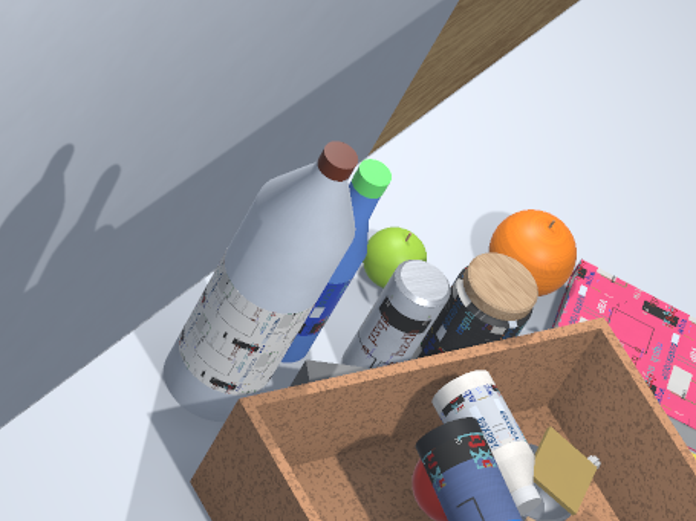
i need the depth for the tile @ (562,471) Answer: 3 m
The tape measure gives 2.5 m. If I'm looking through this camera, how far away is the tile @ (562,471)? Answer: 2.5 m
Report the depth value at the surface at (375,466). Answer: 2.5 m
